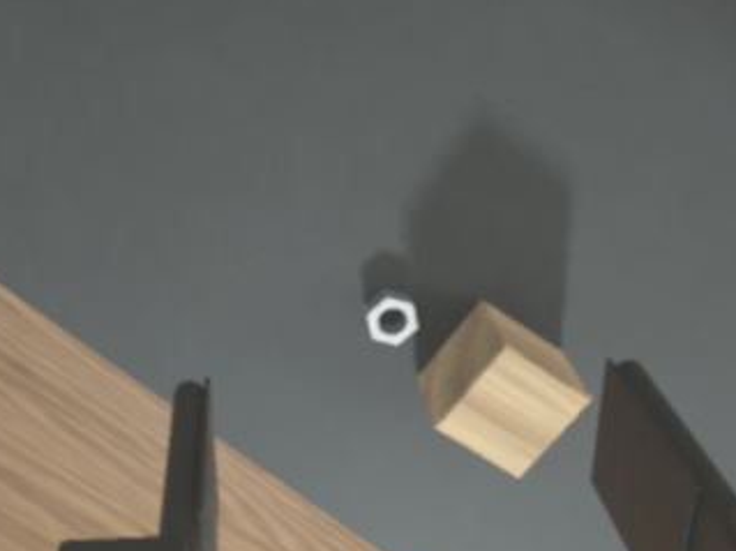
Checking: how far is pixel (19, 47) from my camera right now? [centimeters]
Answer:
around 32 centimetres
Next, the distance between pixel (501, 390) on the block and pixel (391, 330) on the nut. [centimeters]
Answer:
around 4.7 centimetres
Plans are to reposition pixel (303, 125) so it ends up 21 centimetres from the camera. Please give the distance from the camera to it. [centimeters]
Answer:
around 34 centimetres
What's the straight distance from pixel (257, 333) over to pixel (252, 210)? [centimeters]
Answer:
around 4.6 centimetres
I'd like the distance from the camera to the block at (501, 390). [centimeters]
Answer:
around 34.3 centimetres
